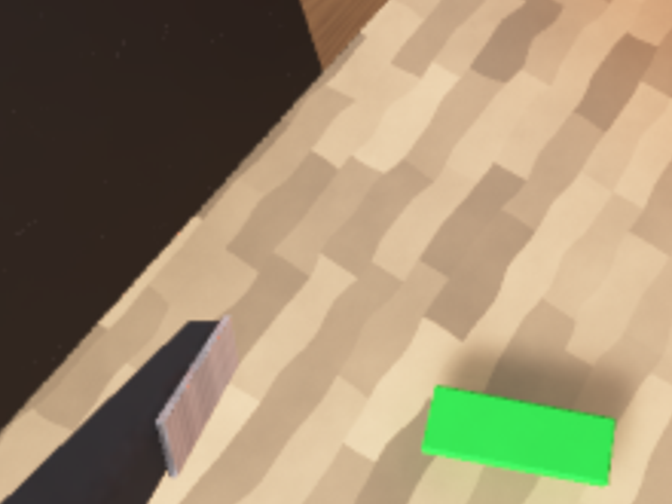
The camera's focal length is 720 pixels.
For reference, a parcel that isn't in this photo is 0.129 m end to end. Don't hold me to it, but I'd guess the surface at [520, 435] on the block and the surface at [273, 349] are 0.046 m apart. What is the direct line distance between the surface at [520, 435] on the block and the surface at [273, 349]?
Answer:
Approximately 0.15 m.
